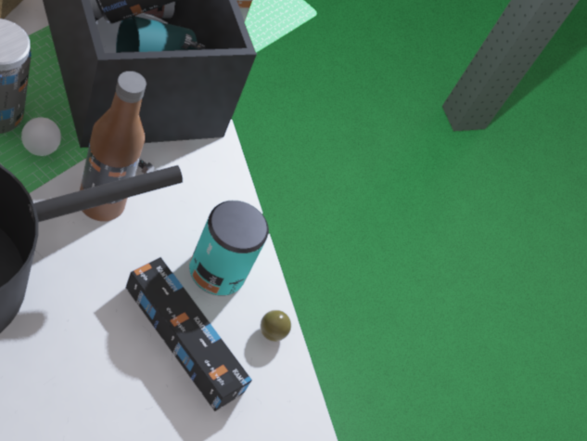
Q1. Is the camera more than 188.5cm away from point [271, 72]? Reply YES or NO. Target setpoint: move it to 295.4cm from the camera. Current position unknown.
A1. YES

